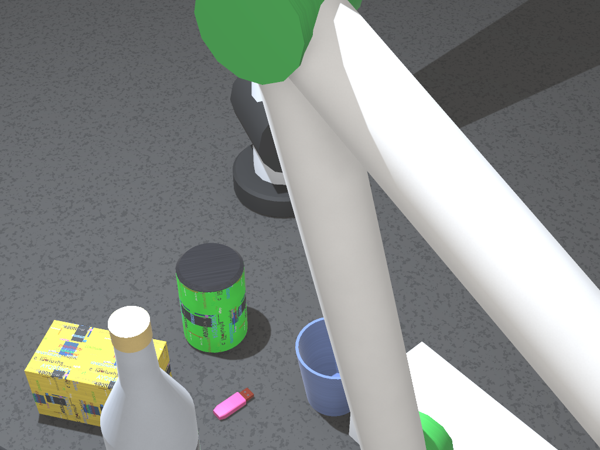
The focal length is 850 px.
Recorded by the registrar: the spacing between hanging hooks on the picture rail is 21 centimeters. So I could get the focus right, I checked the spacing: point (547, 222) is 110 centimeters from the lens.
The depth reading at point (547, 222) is 110 centimeters.
